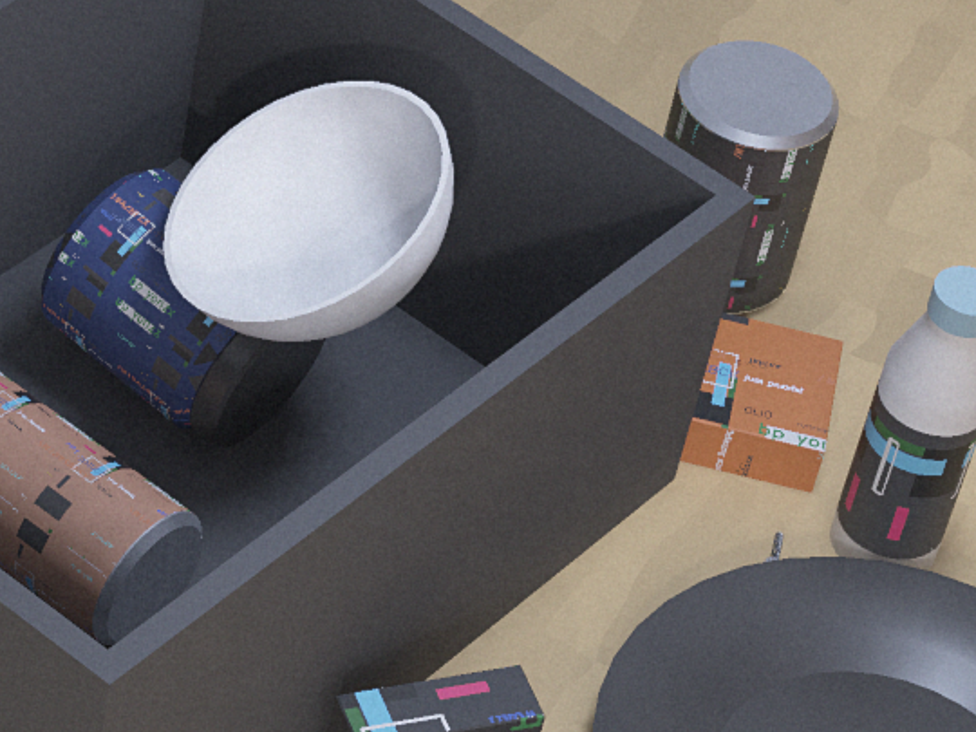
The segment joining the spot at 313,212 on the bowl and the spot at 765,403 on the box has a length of 0.2 metres.
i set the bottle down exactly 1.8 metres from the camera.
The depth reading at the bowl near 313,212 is 1.8 metres.
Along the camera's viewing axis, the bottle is 1.8 metres out.
